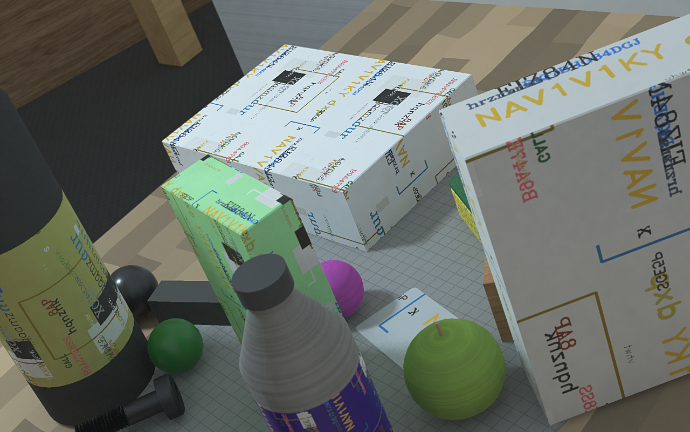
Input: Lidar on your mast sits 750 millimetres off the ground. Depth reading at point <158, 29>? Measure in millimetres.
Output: About 3105 millimetres.
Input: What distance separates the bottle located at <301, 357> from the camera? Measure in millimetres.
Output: About 601 millimetres.
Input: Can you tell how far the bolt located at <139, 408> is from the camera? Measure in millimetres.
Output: About 794 millimetres.
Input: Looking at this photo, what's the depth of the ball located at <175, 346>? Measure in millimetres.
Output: About 818 millimetres.
